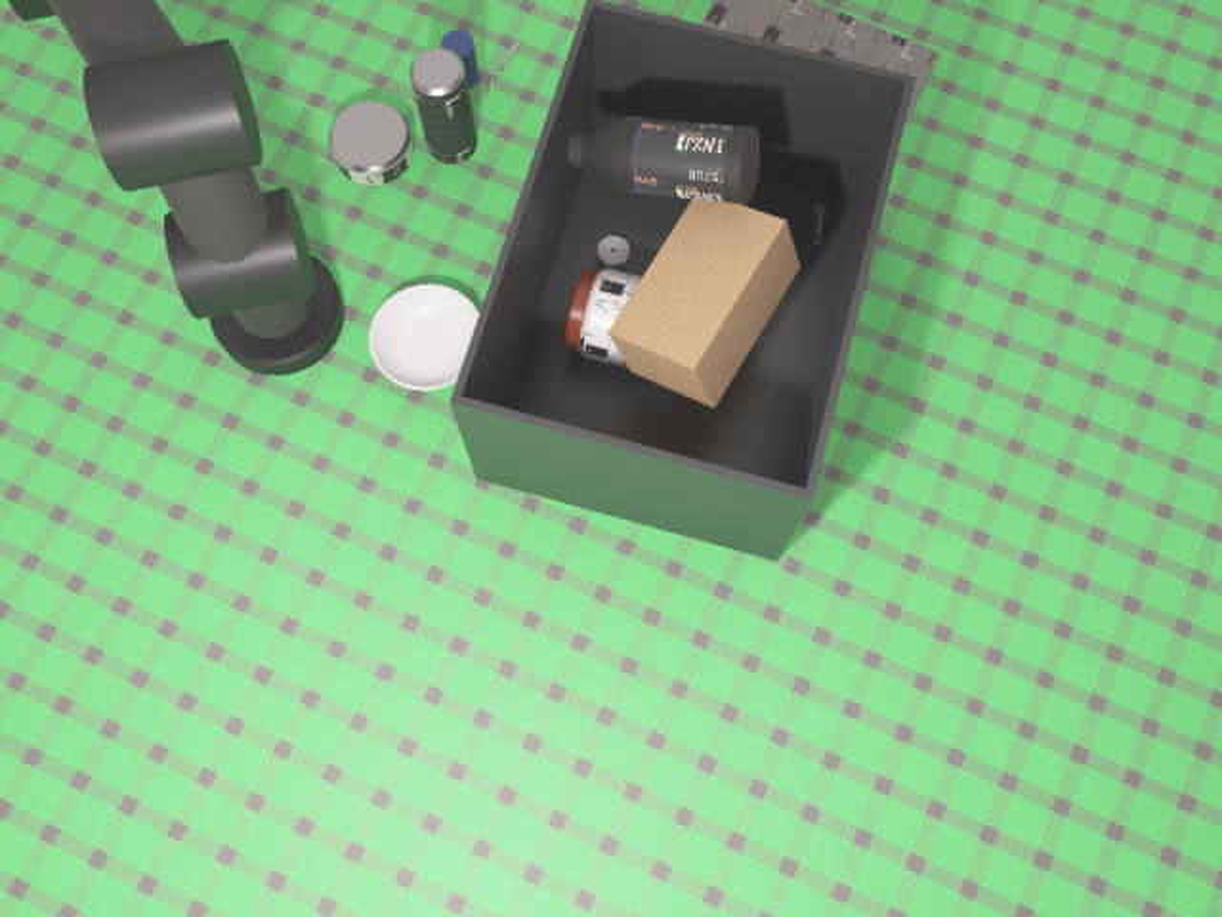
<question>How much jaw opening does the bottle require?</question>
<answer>roughly 6.3 cm</answer>
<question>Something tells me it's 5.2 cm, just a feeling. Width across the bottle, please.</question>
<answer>roughly 6.3 cm</answer>
